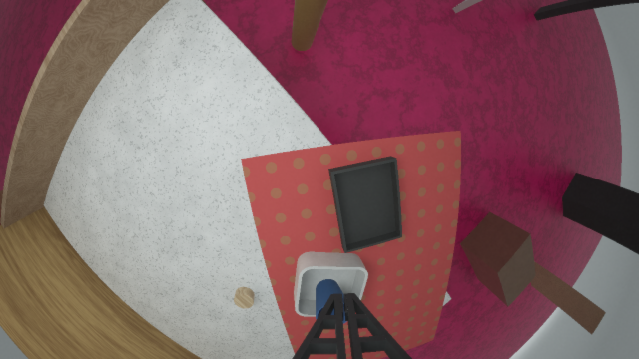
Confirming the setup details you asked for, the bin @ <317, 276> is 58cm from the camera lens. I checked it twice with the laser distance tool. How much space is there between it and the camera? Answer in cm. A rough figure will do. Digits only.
58
